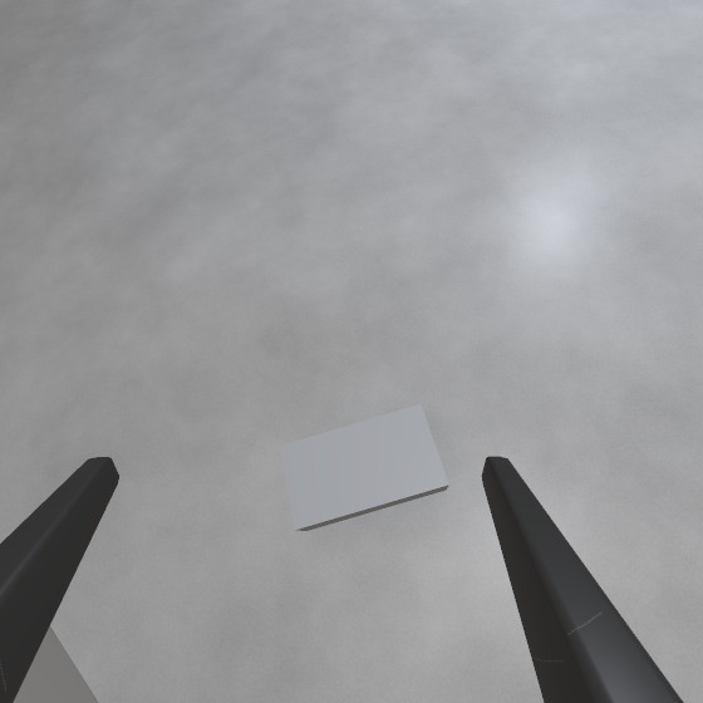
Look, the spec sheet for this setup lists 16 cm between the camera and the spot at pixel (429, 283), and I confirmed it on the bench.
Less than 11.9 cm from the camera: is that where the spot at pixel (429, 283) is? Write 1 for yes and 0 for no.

0

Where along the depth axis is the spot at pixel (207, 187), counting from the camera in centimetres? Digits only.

19.8

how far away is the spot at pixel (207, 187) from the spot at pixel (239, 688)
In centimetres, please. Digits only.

19.2

